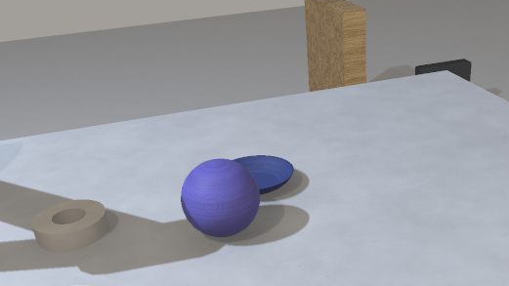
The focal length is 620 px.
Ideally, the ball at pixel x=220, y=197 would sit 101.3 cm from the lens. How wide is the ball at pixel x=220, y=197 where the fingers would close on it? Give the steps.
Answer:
Depth ≈ 56.2 cm
Opposite edges: (181, 198), (259, 198)
Size in the image = 259 - 181 = 78 px
Physical size = depth · size in the image / focal length = 56.2 · 78 / 620 = 7.1 cm
